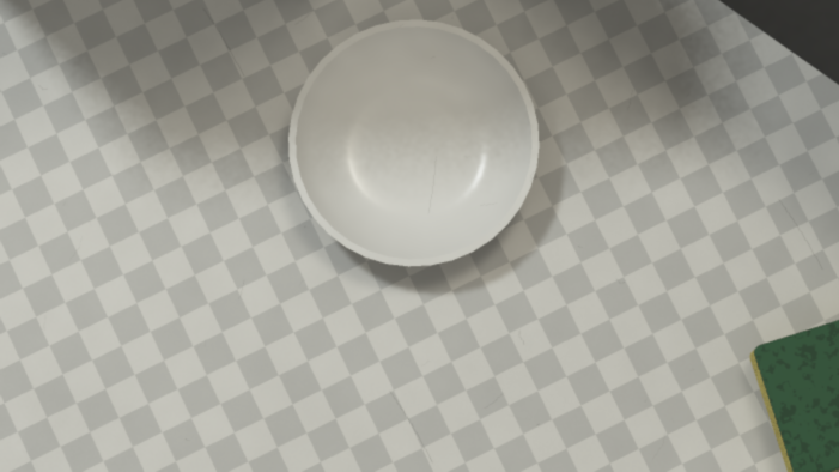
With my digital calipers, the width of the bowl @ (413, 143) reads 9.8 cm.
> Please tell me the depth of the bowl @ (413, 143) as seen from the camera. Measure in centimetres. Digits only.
104
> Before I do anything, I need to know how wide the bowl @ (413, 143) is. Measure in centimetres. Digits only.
9.8
